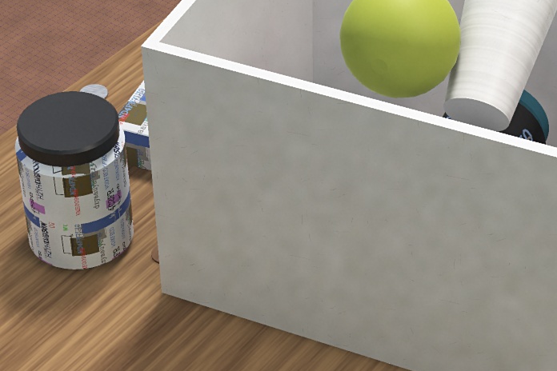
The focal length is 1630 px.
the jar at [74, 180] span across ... 0.076 meters
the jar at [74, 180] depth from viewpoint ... 1.137 meters
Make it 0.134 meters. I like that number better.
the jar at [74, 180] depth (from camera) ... 1.137 meters
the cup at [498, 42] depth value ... 1.095 meters
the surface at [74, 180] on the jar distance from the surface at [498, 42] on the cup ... 0.31 meters
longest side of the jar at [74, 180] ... 0.129 meters
